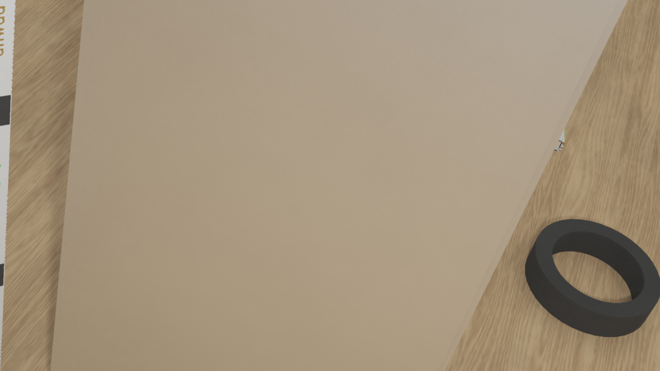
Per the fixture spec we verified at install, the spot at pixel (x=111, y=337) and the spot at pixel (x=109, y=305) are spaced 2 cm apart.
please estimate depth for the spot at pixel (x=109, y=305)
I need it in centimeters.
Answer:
44.5
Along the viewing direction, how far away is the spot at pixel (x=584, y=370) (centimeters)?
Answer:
62.1
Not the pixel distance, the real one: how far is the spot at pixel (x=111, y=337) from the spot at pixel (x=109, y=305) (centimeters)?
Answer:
2
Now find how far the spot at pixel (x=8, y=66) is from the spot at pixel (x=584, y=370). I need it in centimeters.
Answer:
38.5
